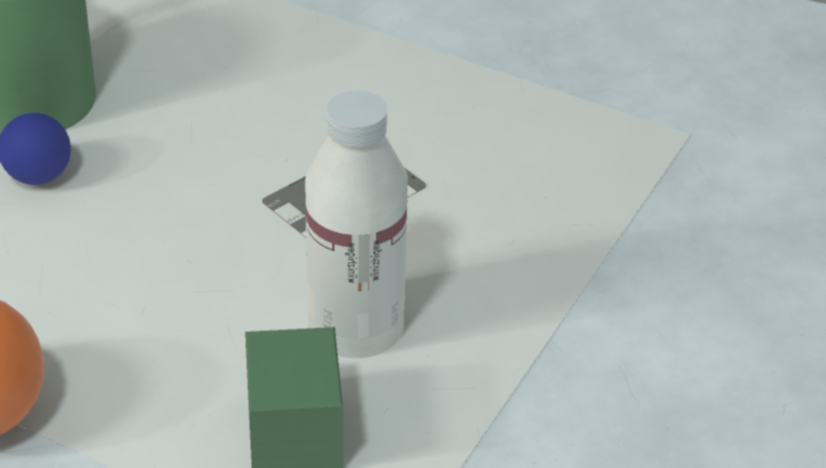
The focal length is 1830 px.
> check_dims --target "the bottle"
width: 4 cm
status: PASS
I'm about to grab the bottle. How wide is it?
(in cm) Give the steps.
Real size = 4.0 cm (as stated)
Answer: 4.0 cm
